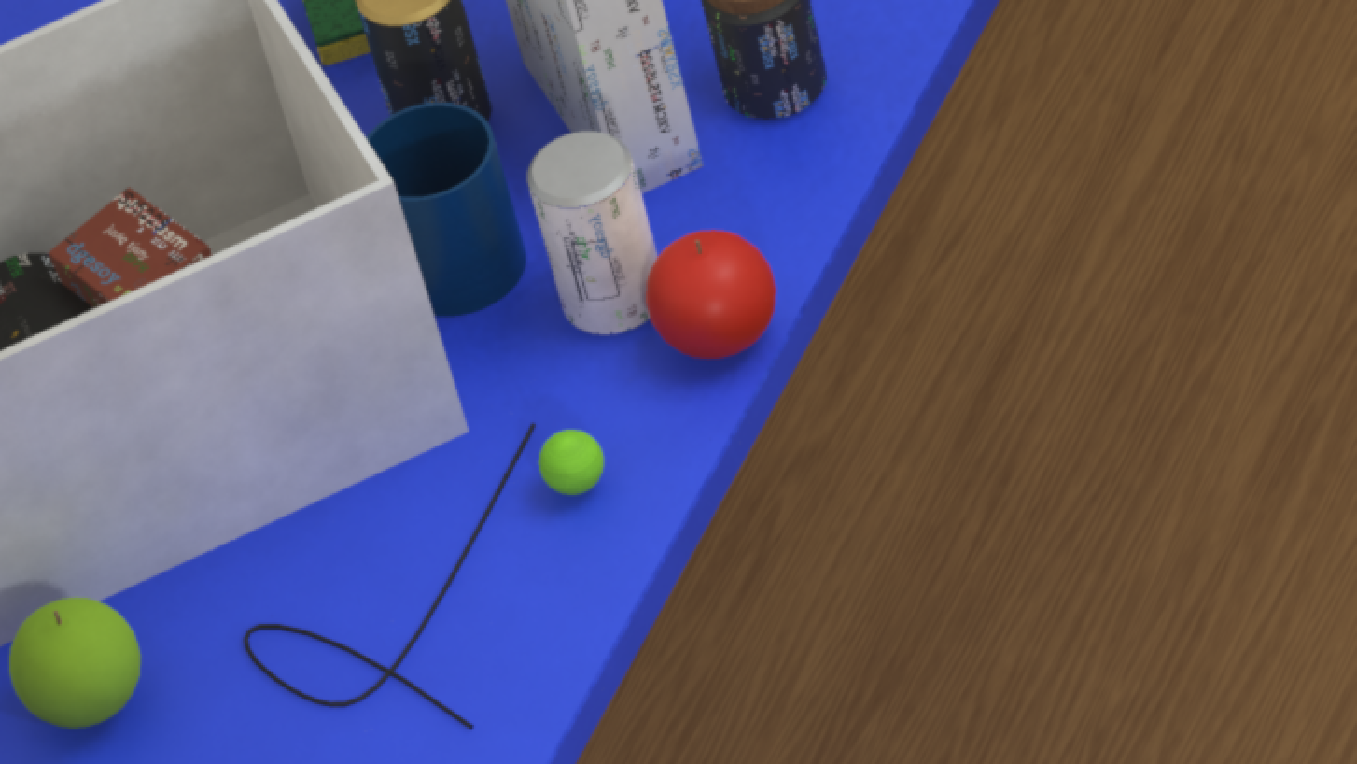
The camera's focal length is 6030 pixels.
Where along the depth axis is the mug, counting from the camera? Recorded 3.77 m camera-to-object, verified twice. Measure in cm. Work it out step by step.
Depth ≈ 377.0 cm, as given
Answer: 377.0 cm
